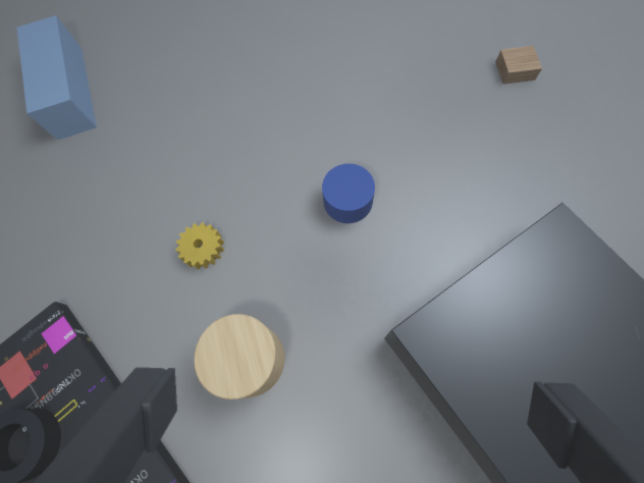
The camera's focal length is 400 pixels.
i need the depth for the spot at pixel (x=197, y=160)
Approx. 0.42 m.
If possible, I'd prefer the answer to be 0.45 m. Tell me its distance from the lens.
Approx. 0.42 m.
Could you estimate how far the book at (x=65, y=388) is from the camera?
Approx. 0.33 m.
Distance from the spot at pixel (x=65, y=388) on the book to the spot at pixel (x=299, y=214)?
Approx. 0.25 m.
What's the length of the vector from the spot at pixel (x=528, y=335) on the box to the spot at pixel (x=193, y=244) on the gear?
Approx. 0.29 m.
